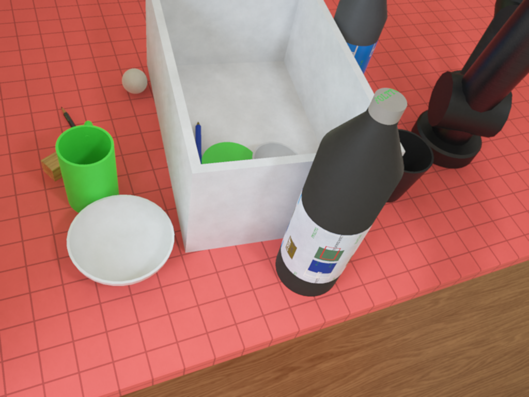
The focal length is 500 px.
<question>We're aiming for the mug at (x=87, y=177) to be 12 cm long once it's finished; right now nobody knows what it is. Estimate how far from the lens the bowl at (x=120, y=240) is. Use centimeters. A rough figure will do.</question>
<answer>66</answer>
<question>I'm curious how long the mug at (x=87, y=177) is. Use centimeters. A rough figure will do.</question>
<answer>10</answer>
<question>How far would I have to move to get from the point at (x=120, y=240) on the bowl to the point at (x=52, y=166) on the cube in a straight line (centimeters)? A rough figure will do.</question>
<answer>14</answer>
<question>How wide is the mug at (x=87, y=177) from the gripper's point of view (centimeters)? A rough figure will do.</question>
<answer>6</answer>
